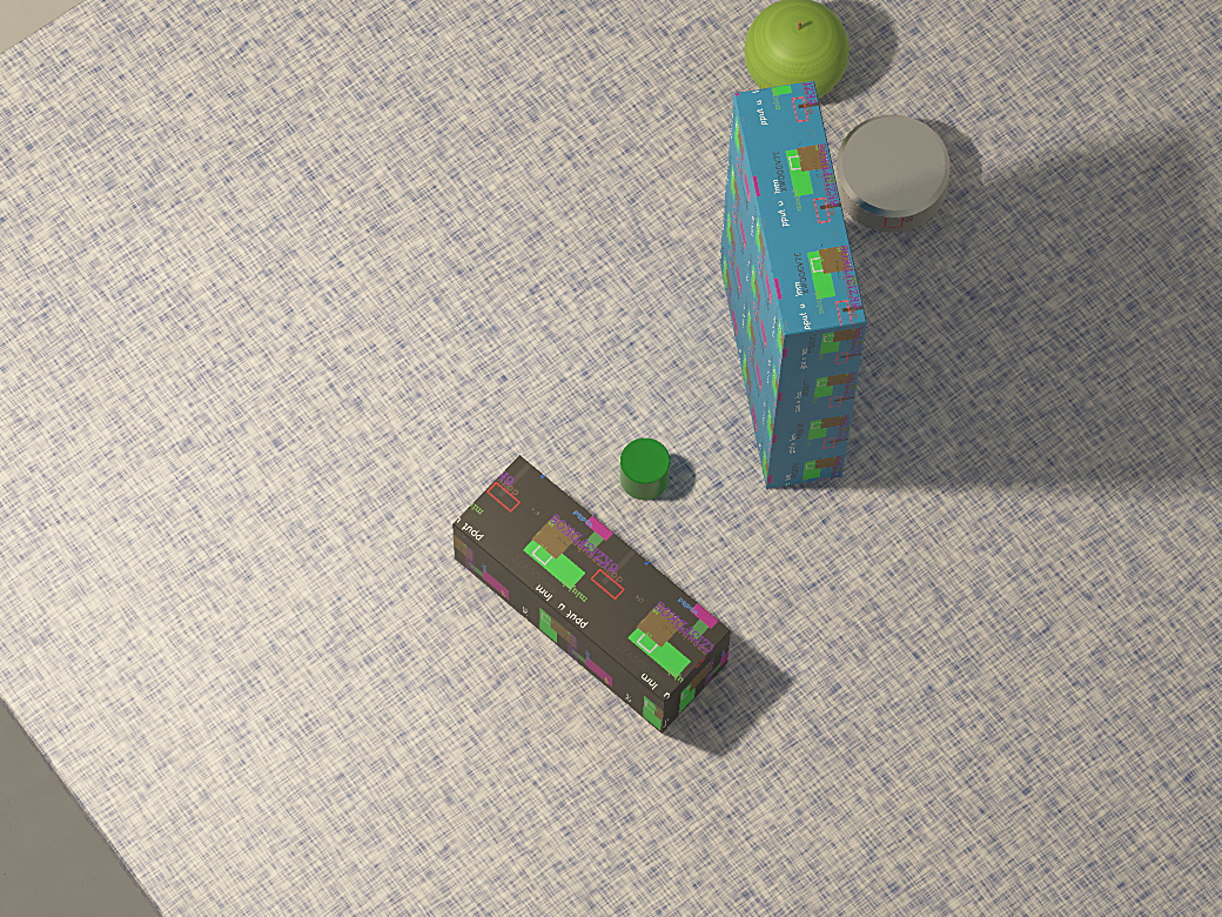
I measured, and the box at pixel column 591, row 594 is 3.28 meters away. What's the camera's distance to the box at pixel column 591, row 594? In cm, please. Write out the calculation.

Depth = 328.0 cm (your figure)
There's nothing to calculate: the depth is 328.0 cm.
